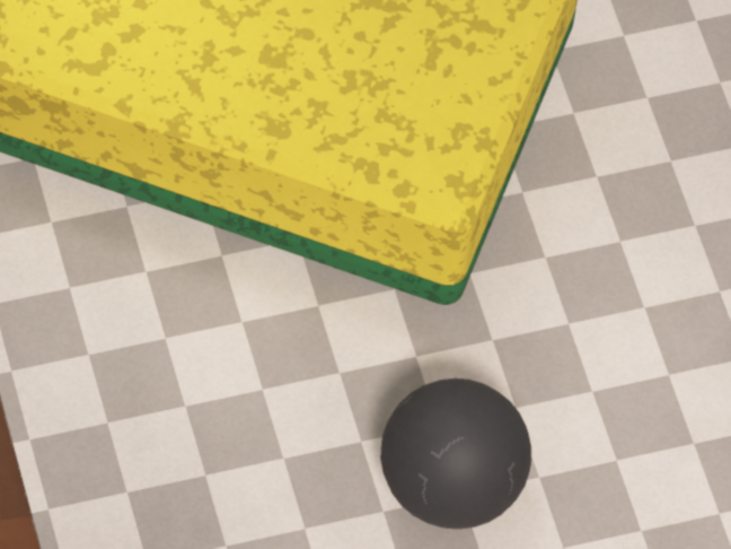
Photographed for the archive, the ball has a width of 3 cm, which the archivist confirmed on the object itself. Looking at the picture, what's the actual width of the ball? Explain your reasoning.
True size ≈ 3.0 cm (given)
So the width is 3.0 cm.
